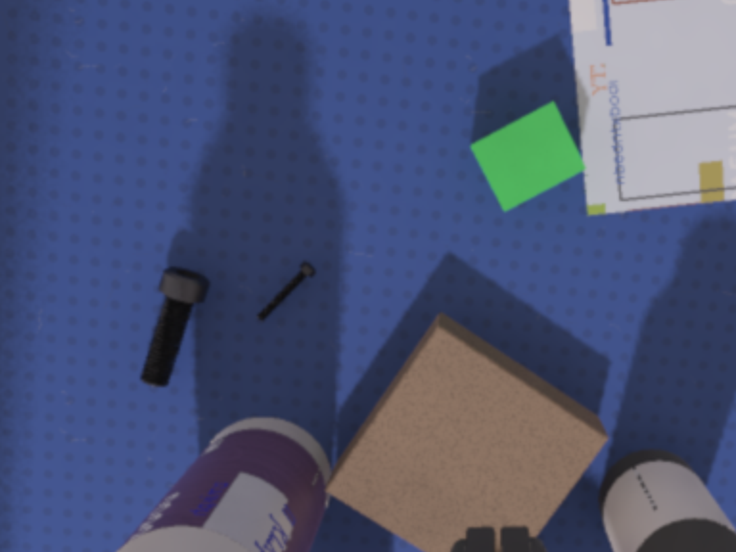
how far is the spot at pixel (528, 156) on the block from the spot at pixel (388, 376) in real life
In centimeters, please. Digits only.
11.2
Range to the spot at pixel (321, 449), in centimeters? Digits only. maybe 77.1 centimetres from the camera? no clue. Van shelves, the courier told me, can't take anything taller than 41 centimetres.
36.7
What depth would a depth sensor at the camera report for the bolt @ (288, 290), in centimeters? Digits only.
35.5
